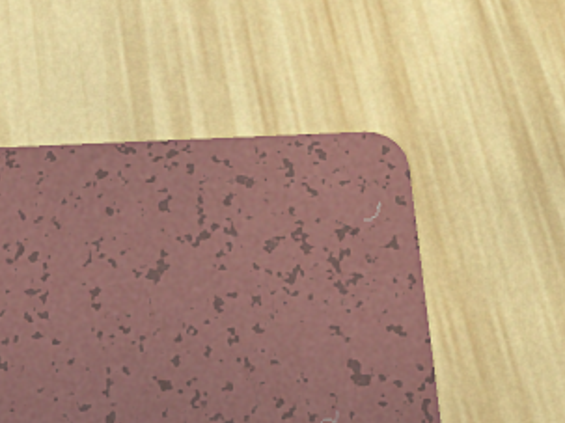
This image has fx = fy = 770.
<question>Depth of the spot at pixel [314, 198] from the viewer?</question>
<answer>20.4 centimetres.</answer>
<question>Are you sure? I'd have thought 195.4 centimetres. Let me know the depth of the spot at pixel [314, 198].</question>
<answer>20.4 centimetres.</answer>
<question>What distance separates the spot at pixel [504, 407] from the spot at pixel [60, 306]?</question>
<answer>11.3 centimetres.</answer>
